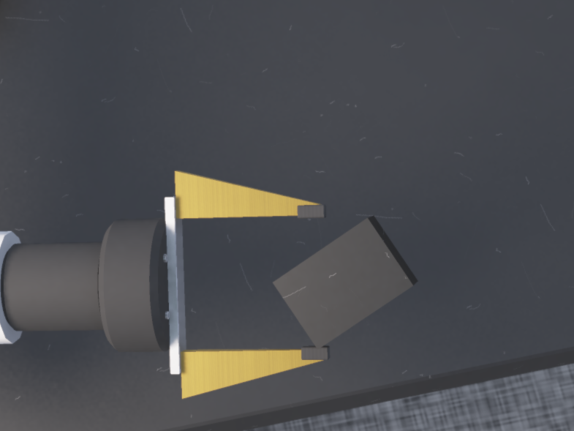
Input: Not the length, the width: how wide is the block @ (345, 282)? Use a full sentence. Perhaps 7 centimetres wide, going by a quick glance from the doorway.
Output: The width across the block @ (345, 282) works out to 4.7 centimetres.
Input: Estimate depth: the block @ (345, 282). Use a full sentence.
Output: The scene depth at the block @ (345, 282) is 106.9 centimetres.
